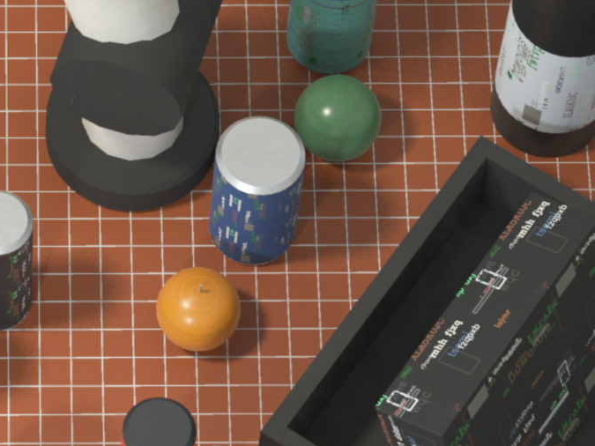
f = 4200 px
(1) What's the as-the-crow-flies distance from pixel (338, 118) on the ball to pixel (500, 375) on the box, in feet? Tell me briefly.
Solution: They're about 1 ft apart.
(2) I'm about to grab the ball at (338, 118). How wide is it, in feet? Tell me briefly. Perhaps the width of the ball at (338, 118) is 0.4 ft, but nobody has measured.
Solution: That'd be about 0.2 ft.
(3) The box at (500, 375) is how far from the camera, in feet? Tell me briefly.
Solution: Roughly 9.8 ft.
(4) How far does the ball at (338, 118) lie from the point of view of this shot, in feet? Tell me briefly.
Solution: Somewhere near 10.4 ft.
